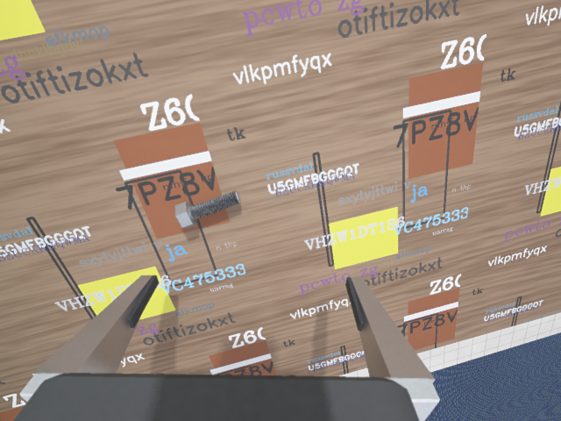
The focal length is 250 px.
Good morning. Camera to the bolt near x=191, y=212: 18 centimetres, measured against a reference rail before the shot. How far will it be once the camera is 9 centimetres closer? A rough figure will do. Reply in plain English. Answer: It works out to 9 centimetres.
